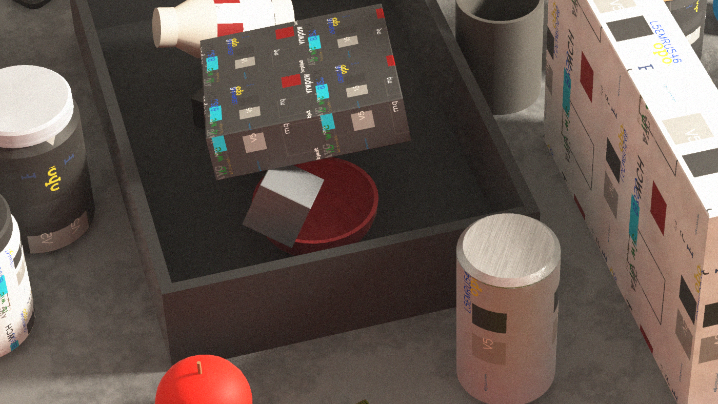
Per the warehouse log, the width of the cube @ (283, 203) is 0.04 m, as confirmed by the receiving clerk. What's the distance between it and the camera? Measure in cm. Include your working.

Actual span = 4.0 cm (as stated)
Edge pixels: (258, 190), (308, 214)
Span in pixels = √((308 − 258)² + (214 − 190)²) = 55 px
Focal length ≈ 2140 px
Depth = focal length × actual span ÷ span in pixels = 2140 × 4.0 ÷ 55 = 155.6 cm
